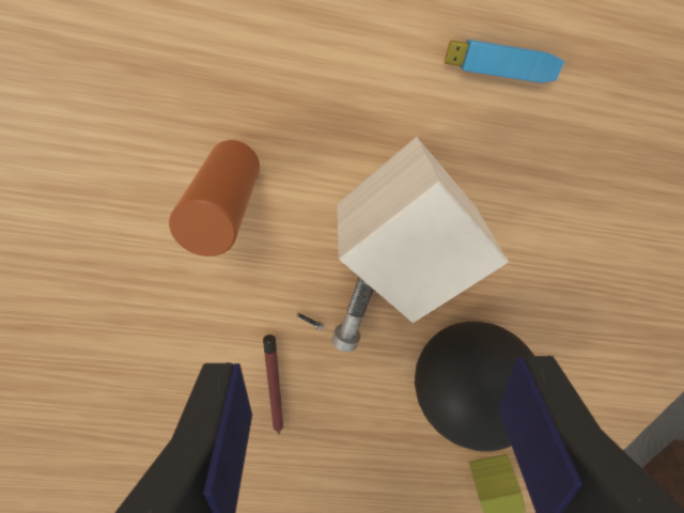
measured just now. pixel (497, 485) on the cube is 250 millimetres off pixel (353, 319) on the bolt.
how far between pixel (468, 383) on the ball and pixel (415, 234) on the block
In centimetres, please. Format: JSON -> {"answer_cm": 10.9}
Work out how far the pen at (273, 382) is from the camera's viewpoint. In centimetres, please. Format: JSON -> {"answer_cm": 32.7}
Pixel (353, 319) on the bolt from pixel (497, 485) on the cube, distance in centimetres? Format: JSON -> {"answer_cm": 25}
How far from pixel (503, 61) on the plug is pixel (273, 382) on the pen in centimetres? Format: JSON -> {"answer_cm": 26.6}
